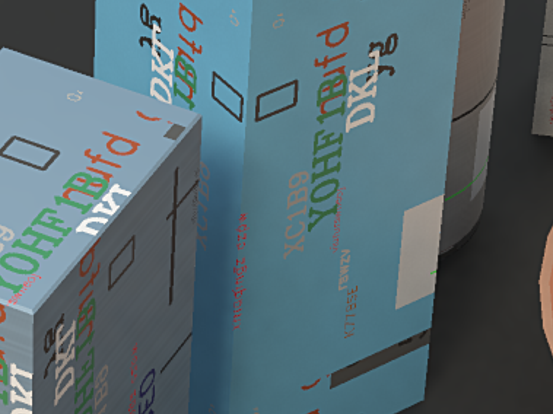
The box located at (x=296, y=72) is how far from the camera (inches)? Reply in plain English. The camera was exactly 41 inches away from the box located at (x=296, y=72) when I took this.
That's given as 41 inches.

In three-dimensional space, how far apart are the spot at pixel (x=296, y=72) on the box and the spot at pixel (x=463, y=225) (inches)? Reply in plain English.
7 inches

